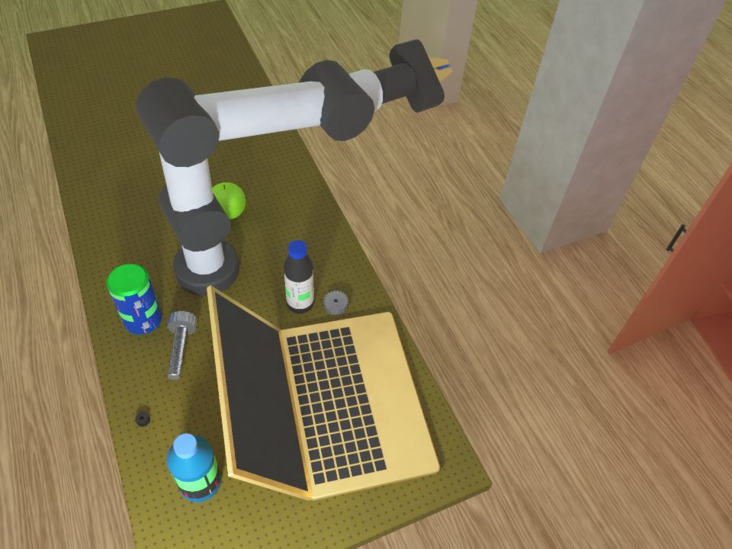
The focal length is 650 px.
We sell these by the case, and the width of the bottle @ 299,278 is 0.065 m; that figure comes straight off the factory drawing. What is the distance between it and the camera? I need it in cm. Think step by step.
Real size = 6.5 cm (from the question)
Endpoints: (284, 277), (313, 276)
Size in pixels = √((313 − 284)² + (277 − 276)²) = 29 px
Depth = focal length × real size ÷ size in pixels = 650 × 6.5 ÷ 29 = 145.7 cm
